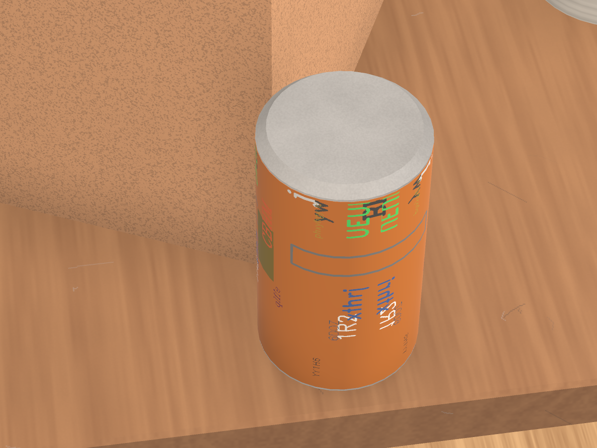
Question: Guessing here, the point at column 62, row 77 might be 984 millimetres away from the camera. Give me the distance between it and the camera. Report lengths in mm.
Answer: 777 millimetres

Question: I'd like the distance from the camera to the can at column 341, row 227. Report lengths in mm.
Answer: 704 millimetres

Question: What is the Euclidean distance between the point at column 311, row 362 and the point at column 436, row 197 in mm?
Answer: 122 millimetres

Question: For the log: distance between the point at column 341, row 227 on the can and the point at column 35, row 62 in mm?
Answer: 155 millimetres

